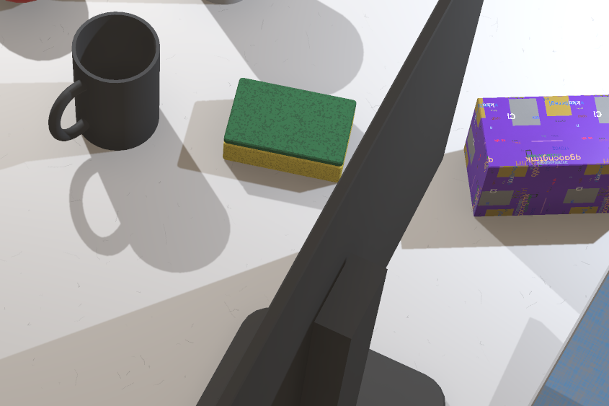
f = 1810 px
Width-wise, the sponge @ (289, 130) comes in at 0.07 metres.
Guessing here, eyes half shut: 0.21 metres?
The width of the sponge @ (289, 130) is 0.07 metres.
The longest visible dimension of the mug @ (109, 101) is 0.12 metres.
